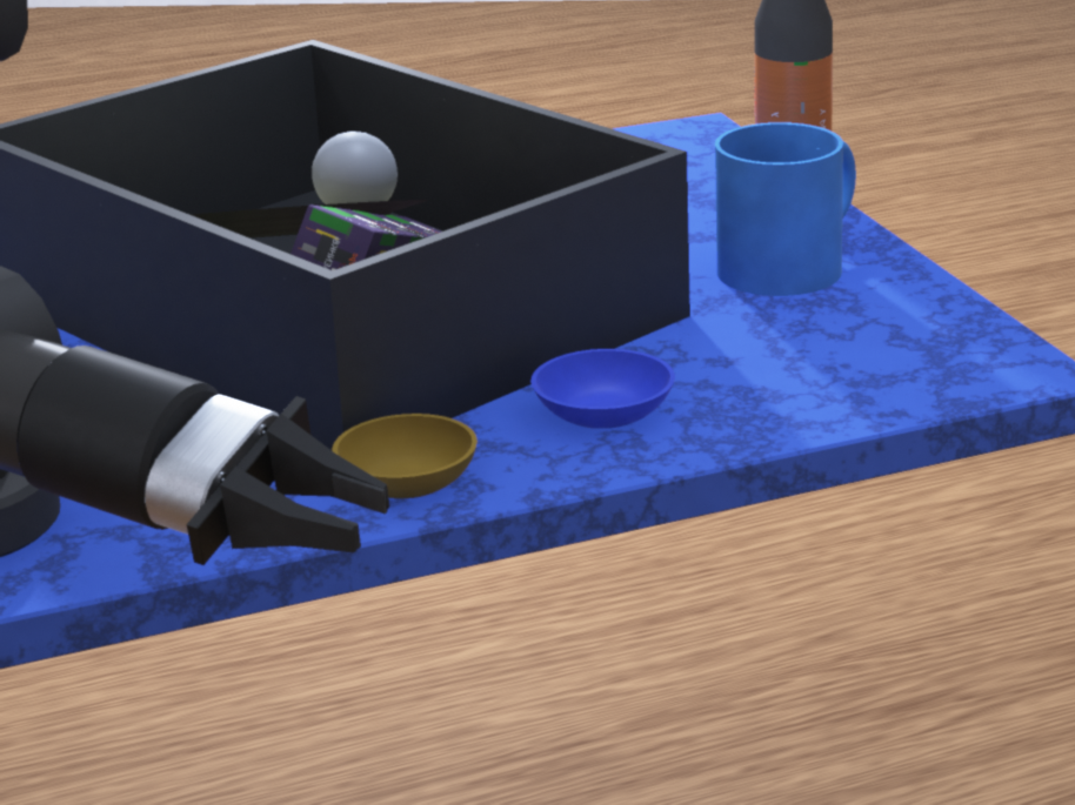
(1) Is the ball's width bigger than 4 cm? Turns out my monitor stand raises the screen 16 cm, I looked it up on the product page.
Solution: Yes.
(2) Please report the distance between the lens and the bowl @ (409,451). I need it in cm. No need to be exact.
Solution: Approx. 140 cm.
